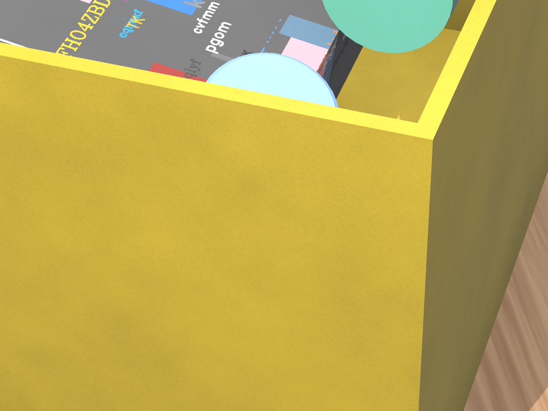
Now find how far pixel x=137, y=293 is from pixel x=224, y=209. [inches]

2in

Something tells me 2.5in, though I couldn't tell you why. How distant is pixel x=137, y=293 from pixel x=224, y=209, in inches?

2in

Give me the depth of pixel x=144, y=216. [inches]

16.8in

